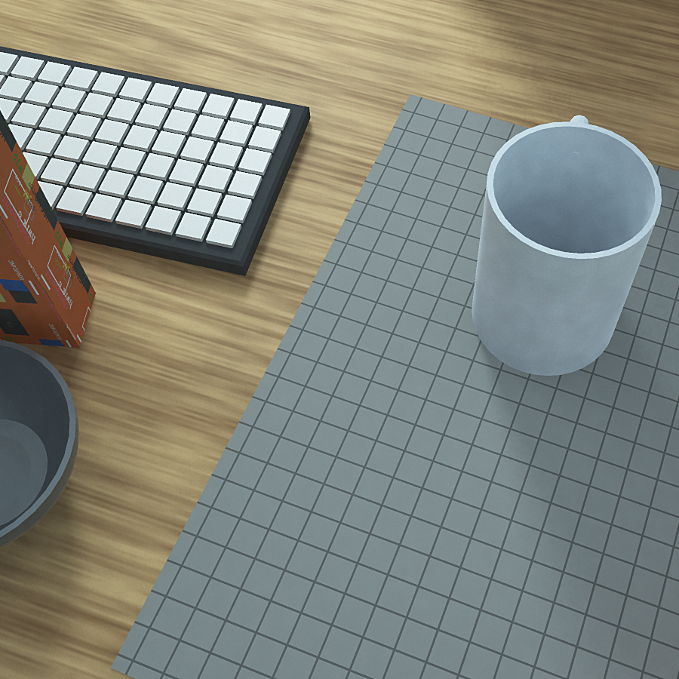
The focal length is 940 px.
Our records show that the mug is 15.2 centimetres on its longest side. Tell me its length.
15.2 centimetres
